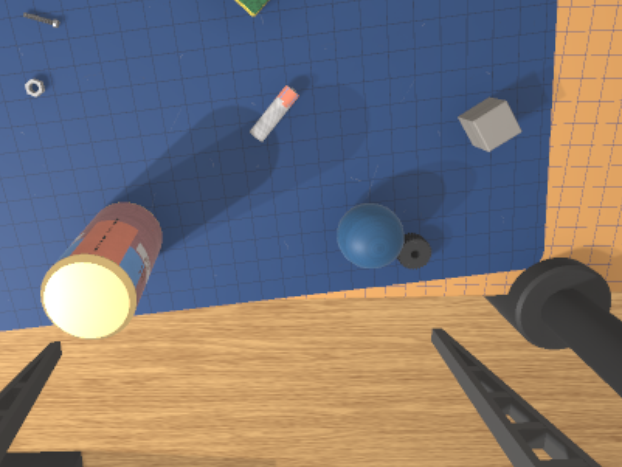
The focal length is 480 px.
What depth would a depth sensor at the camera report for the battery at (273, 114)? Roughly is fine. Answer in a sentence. Relative to the camera, the battery at (273, 114) sits at a depth of 39 cm.
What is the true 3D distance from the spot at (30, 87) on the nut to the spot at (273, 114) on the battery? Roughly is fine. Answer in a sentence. A straight line from the spot at (30, 87) on the nut to the spot at (273, 114) on the battery would be 21 cm long.
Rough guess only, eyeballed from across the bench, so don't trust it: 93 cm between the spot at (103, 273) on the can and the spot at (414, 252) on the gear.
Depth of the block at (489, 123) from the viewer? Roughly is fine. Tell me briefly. The block at (489, 123) sits 41 cm from the camera.
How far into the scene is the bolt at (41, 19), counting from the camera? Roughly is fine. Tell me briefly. The depth of the bolt at (41, 19) is 35 cm.
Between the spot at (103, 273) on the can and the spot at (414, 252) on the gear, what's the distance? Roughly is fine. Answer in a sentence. The direct distance between the spot at (103, 273) on the can and the spot at (414, 252) on the gear works out to 28 cm.
